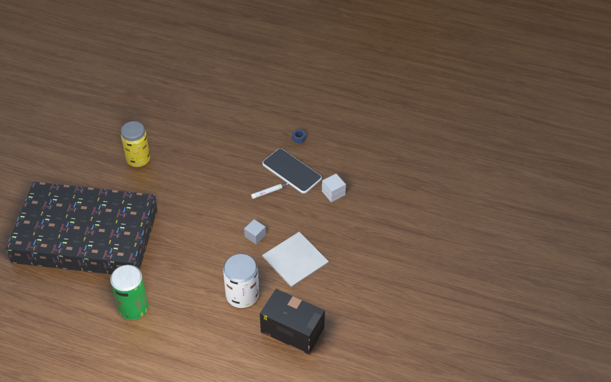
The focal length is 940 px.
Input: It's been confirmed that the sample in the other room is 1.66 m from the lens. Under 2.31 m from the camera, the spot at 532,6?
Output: No.
